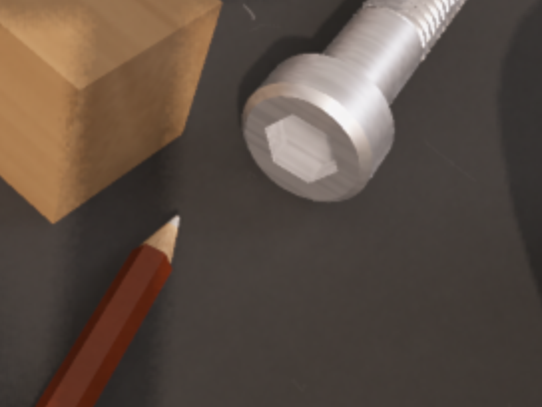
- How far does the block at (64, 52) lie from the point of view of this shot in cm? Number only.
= 16.6
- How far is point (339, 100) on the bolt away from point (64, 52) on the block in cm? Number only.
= 4.7
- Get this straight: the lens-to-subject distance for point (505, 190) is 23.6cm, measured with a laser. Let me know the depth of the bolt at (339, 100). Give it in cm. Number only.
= 20.1
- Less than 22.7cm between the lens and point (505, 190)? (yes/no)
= no
